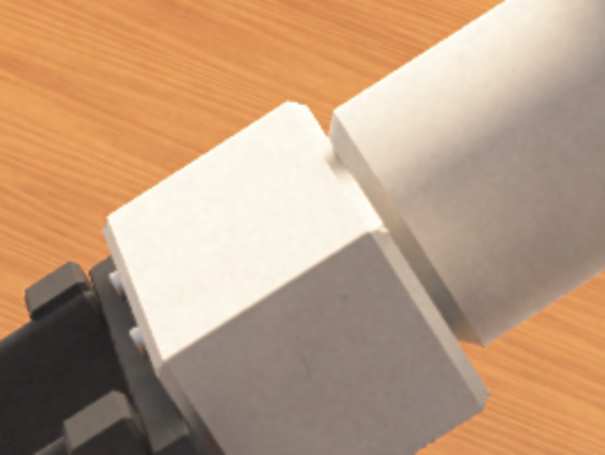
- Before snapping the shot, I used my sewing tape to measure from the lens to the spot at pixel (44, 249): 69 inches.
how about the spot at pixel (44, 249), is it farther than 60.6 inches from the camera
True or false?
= true
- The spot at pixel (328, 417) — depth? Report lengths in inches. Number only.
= 32.7
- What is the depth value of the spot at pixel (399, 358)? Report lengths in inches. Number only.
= 32.7
